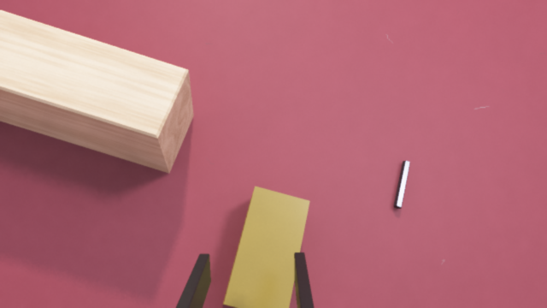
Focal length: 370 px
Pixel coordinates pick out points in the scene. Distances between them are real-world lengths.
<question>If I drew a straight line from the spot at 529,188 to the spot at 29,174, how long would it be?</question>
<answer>0.305 m.</answer>
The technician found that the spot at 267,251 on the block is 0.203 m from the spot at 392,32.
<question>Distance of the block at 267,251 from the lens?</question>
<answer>0.185 m.</answer>
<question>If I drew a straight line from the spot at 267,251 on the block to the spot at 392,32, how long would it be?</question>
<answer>0.203 m.</answer>
